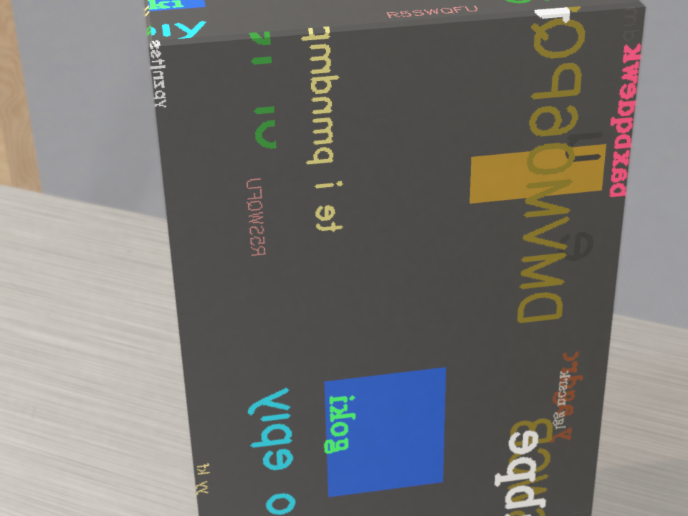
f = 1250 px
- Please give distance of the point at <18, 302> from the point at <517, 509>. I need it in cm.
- about 24 cm
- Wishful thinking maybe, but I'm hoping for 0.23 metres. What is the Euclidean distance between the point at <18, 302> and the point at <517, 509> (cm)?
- about 24 cm
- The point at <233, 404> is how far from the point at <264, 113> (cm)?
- about 6.6 cm
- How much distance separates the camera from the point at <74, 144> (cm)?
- about 259.9 cm
